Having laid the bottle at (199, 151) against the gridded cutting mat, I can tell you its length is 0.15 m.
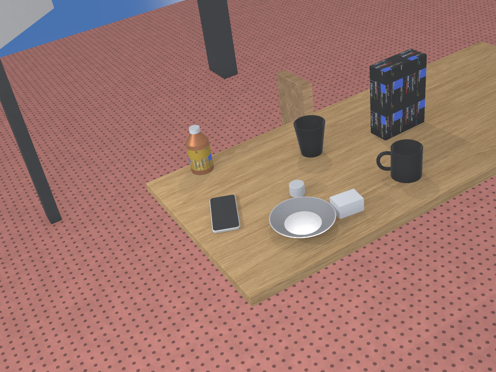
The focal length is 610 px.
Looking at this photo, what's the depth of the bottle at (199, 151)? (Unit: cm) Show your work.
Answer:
Physical span ≈ 15.0 cm (given)
Edge pixels: (193, 125), (203, 174)
Span in the image = √((203 − 193)² + (174 − 125)²) = 50 px
Depth = focal length × physical span / span in the image = 610 × 15.0 / 50 = 183.0 cm
